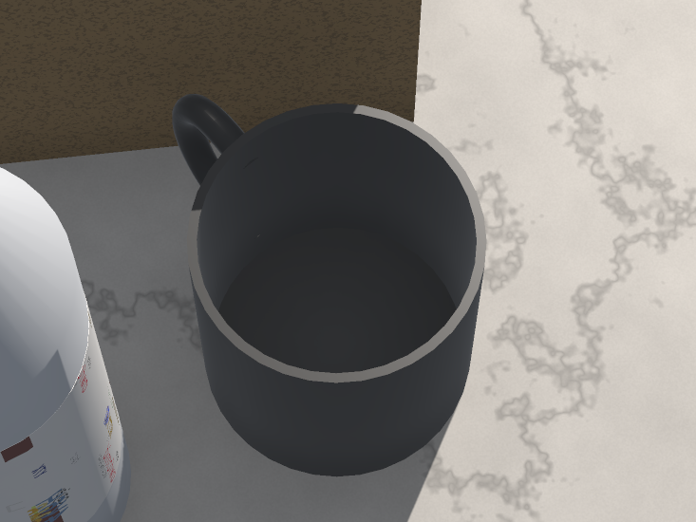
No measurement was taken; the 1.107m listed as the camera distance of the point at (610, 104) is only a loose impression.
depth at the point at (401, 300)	0.864m.
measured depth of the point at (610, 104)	0.895m.
